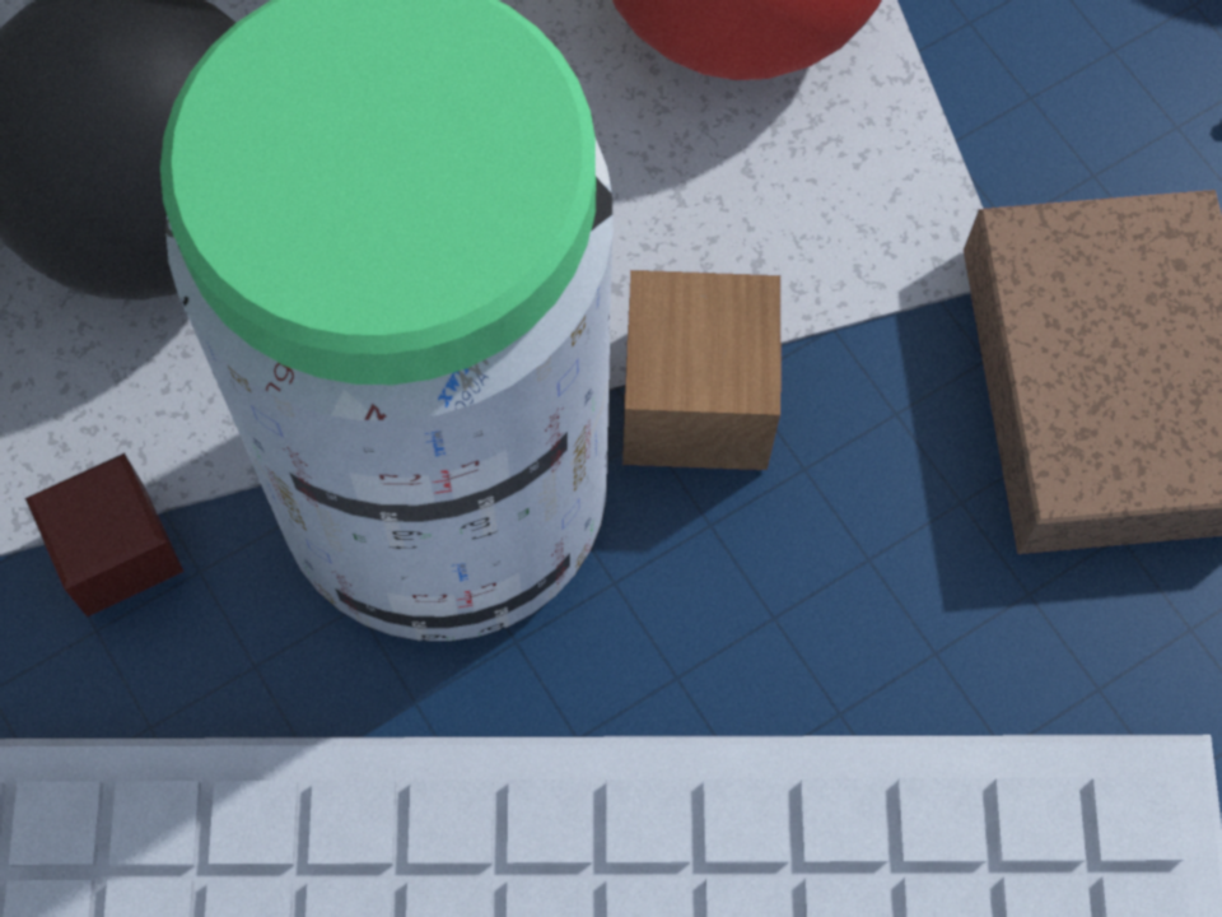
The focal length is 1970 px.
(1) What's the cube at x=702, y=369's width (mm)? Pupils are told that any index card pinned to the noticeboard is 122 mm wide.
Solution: ~31 mm
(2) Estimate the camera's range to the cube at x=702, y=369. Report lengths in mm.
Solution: ~398 mm
